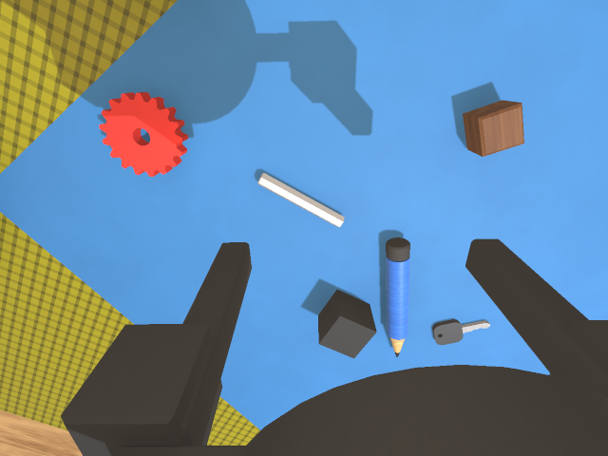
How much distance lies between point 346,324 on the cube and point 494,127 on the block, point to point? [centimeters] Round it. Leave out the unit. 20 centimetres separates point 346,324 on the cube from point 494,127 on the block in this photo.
20
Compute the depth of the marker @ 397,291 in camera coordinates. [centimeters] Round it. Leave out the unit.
30
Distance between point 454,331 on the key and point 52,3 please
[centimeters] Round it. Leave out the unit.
45
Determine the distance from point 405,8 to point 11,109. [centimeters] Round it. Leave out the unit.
31
